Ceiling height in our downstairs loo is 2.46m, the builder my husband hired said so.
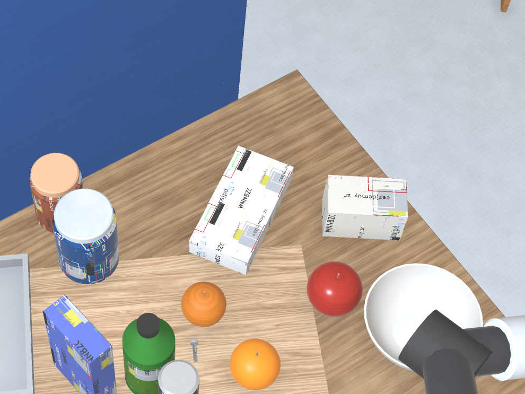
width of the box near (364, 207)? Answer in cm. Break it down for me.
Distance ~ 168.6 cm
Edges: (322, 205), (407, 209)
Span in pixels = sqrt((407 - 322)**2 + (209 - 205)**2) = 85 px
Focal length ~ 1150 px
Actual span = distance * span in pixels / focal length = 168.6 * 85 / 1150 = 12.5 cm
